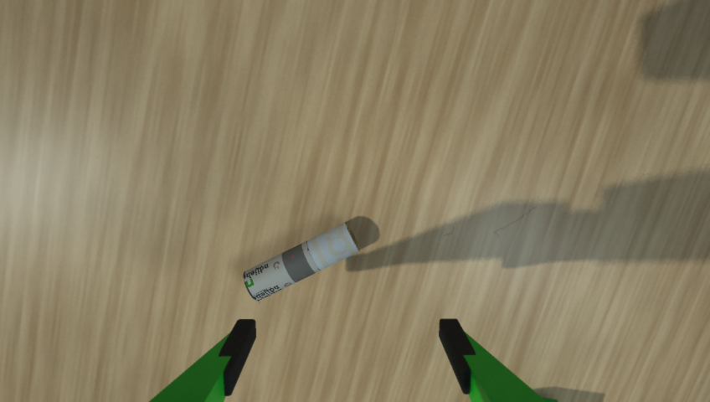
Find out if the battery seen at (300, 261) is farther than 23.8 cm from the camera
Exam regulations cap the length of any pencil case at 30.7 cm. No
